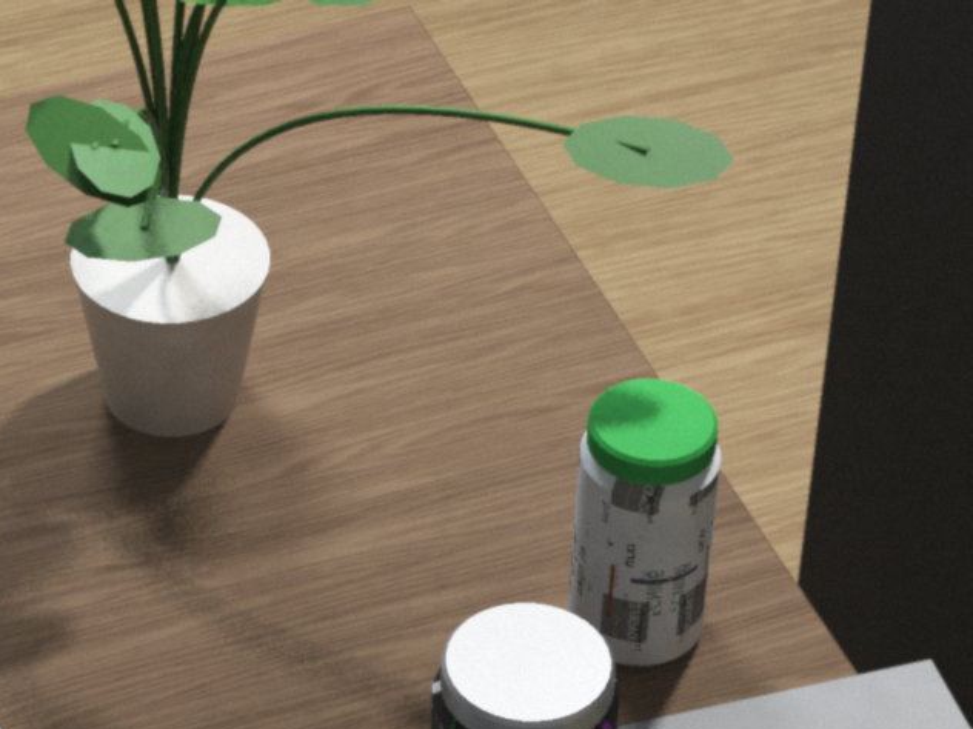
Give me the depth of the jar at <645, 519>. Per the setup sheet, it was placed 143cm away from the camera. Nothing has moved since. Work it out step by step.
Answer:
Depth = 143.0 cm (from the question)
Answer: 143.0 cm
